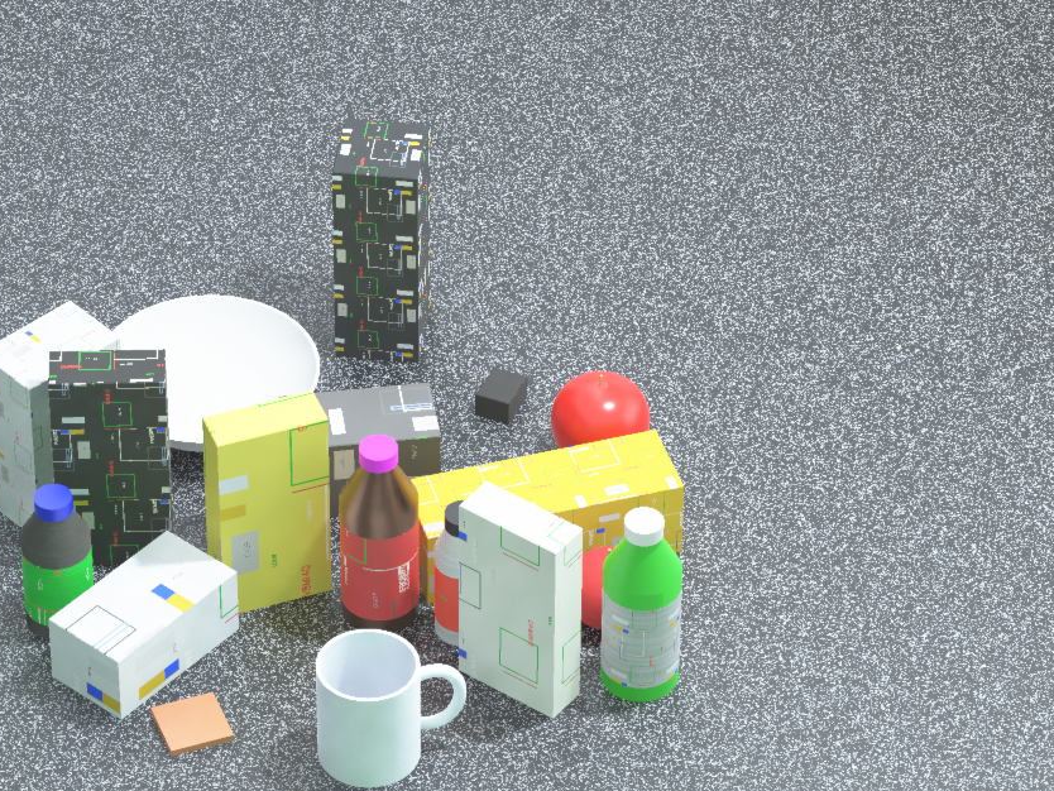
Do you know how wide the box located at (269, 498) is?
That'd be about 10 centimeters.
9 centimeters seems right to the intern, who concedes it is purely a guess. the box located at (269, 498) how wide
About 10 centimeters.
